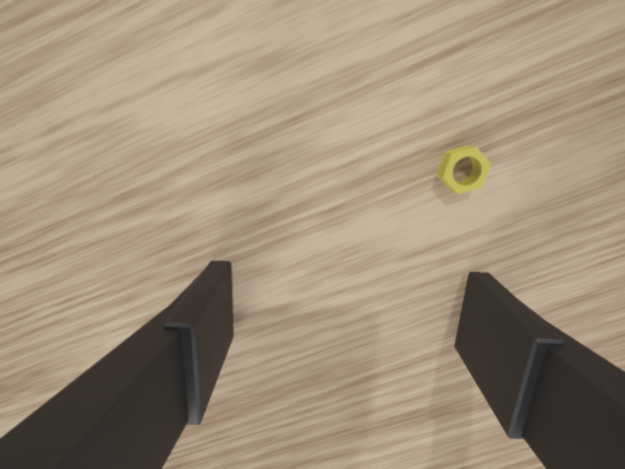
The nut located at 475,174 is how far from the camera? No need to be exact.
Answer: roughly 8 centimeters
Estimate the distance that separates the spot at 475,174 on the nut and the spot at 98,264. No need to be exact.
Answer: roughly 10 centimeters
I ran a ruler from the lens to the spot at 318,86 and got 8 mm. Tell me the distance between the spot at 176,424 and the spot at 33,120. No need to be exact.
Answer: roughly 8 centimeters
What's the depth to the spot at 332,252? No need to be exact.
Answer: roughly 9 centimeters
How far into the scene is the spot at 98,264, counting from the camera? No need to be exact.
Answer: roughly 9 centimeters
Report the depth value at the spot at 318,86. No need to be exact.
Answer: It looks closer to 8 centimeters, so I'd double-check that 8 mm.
